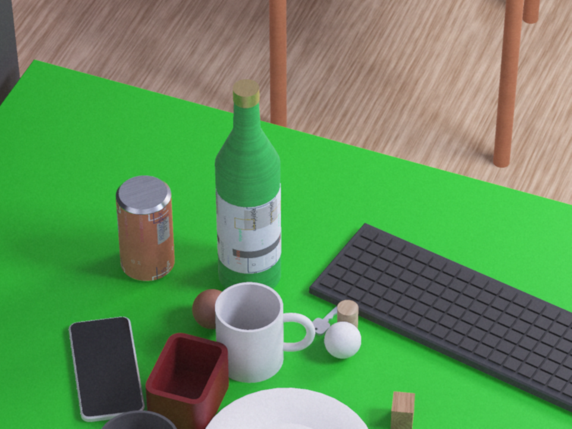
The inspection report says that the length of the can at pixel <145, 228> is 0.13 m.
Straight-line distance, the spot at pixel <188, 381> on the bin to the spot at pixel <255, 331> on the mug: 0.11 m.
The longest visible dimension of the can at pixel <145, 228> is 0.13 m.
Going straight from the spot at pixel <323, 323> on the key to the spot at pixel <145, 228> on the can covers 0.23 m.
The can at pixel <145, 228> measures 0.06 m across.
